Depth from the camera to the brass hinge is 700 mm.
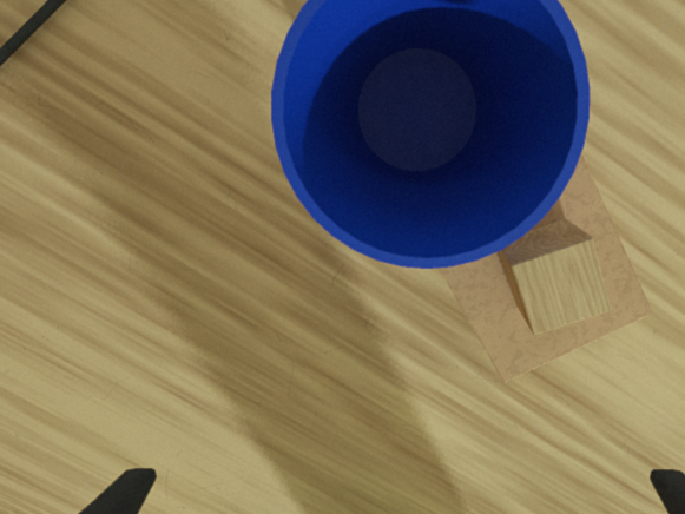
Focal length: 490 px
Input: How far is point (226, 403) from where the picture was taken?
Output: Point (226, 403) has a depth from the camera of 255 mm.
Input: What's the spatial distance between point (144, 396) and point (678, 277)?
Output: Going straight from point (144, 396) to point (678, 277) covers 264 mm.
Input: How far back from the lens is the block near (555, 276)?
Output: The range from the camera to the block near (555, 276) is 164 mm.
